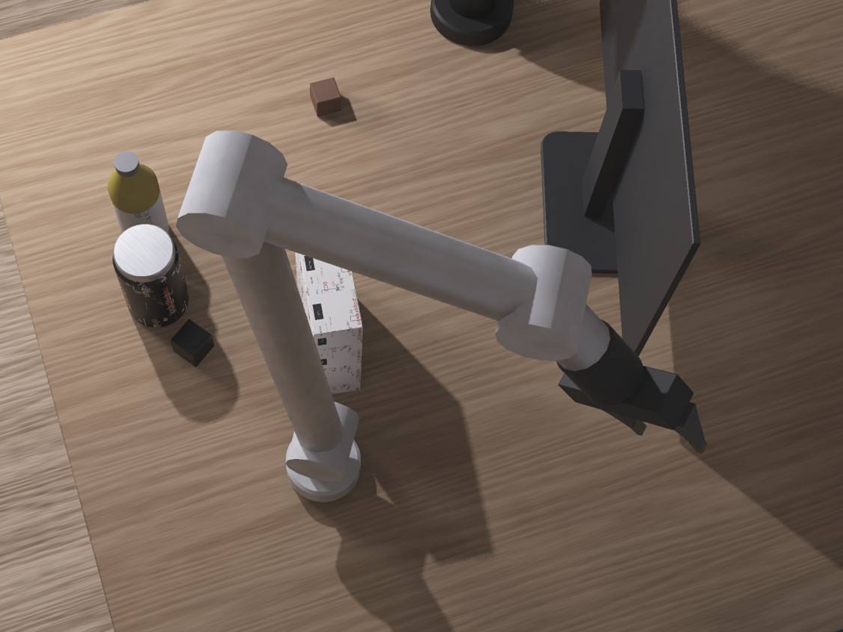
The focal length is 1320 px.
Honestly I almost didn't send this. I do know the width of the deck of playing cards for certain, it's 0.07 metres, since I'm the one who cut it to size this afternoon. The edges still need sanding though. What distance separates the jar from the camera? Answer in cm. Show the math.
Real size ≈ 7.9 cm
Edge pixels: (120, 285), (181, 265)
Apparent size = √((181 - 120)² + (285 - 265)²) = 64 px
Distance from the camera = focal length × real size / apparent size = 1320 × 7.9 / 64 = 162.9 cm
